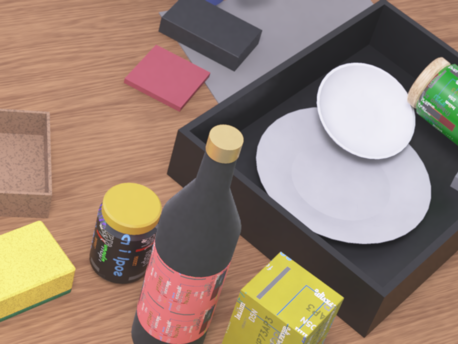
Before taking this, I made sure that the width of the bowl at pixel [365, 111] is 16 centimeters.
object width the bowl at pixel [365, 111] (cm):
16
